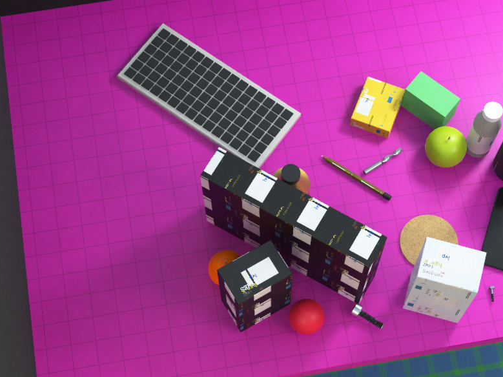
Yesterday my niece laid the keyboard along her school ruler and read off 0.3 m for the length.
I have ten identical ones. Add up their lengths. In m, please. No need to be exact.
3 m
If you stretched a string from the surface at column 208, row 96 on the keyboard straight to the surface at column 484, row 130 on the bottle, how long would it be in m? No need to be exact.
0.5 m
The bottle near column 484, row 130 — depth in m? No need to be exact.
1.7 m
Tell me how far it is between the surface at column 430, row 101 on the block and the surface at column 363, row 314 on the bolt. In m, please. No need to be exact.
0.4 m
